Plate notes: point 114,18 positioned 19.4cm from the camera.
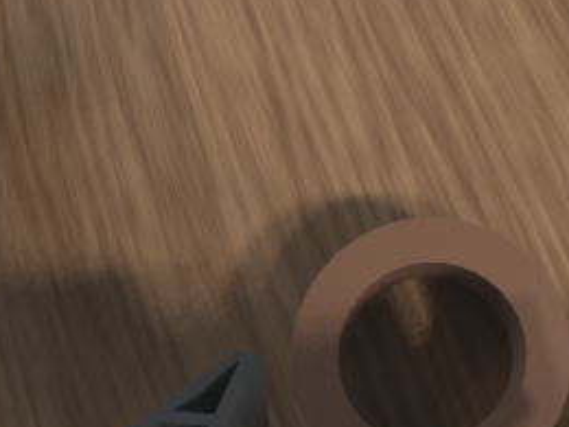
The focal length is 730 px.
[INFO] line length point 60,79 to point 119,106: 2.1cm
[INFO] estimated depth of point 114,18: 19.4cm
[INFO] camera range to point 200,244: 17.5cm
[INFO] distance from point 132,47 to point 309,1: 4.9cm
